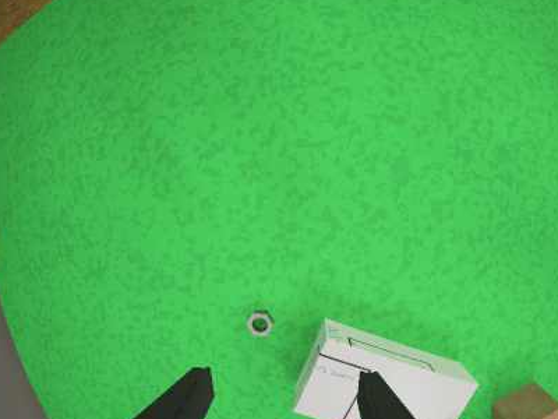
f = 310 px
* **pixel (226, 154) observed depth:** 8 in
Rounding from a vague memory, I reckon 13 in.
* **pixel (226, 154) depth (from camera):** 8 in
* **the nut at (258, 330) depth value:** 8 in
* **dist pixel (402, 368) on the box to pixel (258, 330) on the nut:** 4 in
